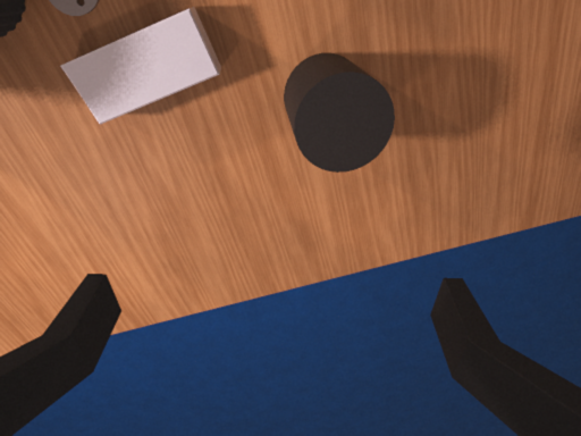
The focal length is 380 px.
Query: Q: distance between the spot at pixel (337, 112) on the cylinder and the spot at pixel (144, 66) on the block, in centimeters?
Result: 10.8 cm
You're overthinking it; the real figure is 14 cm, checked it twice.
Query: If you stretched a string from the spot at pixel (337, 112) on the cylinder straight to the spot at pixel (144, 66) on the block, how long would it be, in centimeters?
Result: 14 cm
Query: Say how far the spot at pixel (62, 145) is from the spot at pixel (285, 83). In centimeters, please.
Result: 19.4 cm
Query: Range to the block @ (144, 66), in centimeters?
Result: 26.5 cm
